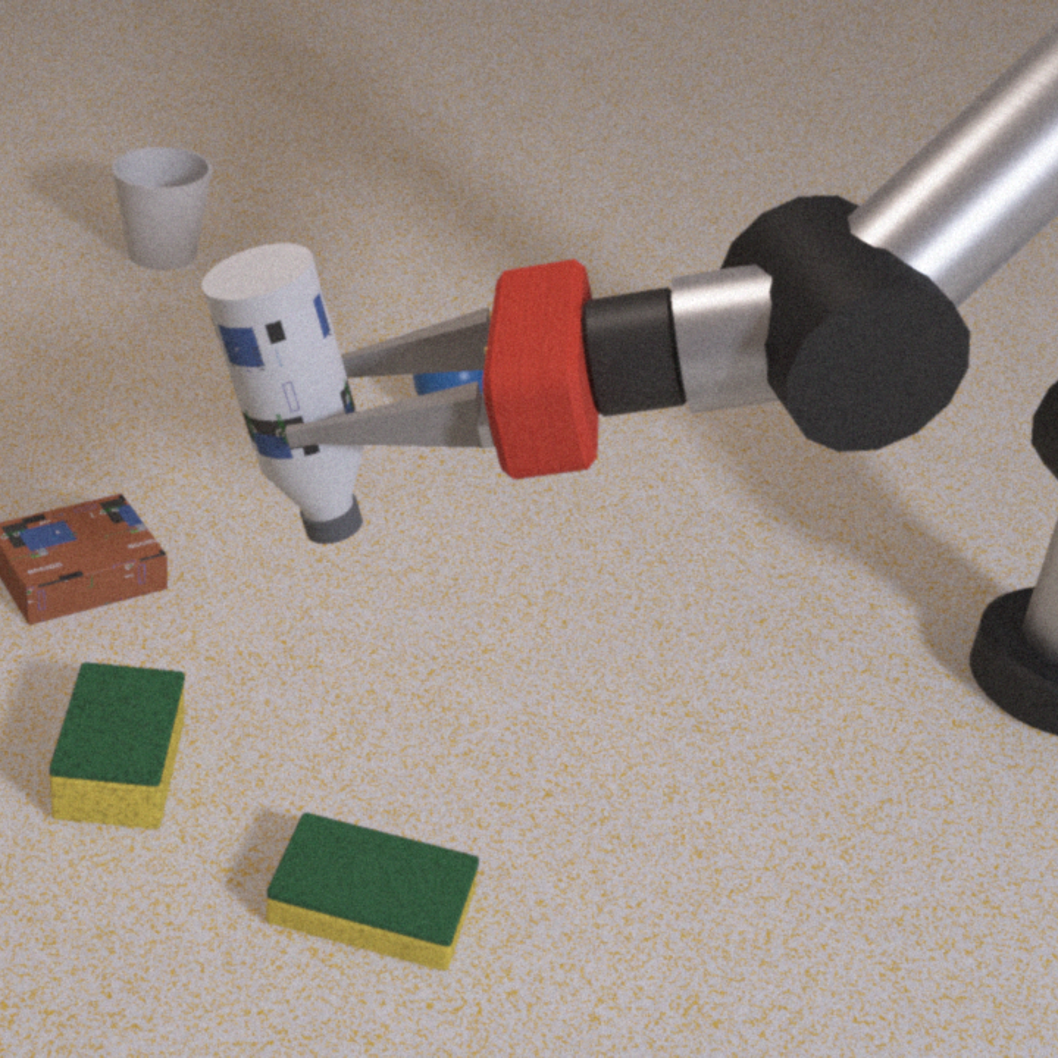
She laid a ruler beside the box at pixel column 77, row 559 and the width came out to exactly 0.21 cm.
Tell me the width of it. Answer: About 9.7 cm, going by the photo. Is 0.21 cm a typo?
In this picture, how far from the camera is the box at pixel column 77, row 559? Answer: 116.2 cm
